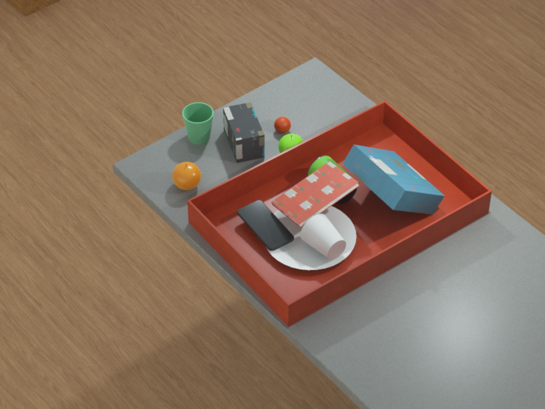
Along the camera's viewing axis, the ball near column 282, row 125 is 3.65 m out.
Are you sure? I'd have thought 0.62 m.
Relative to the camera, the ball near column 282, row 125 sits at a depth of 3.65 m.
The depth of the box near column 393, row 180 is 3.36 m.
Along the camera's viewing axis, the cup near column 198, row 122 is 3.67 m out.
